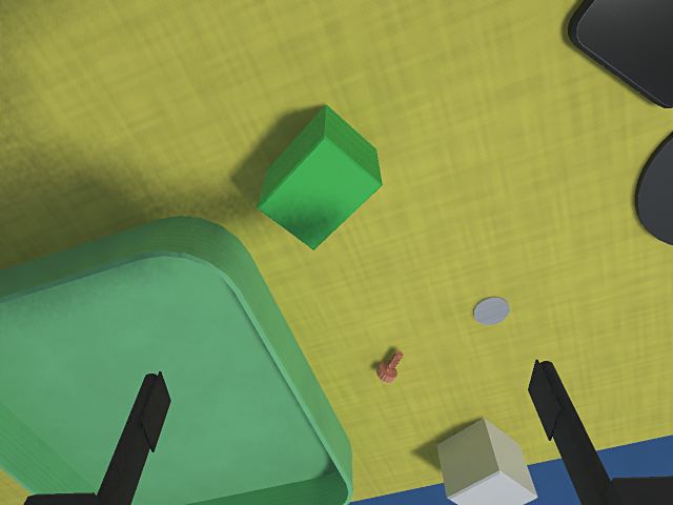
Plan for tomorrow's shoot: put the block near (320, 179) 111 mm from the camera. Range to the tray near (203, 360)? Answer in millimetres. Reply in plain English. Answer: Looks like 359 mm.
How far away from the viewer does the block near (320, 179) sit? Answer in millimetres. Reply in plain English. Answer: Maybe 232 mm.
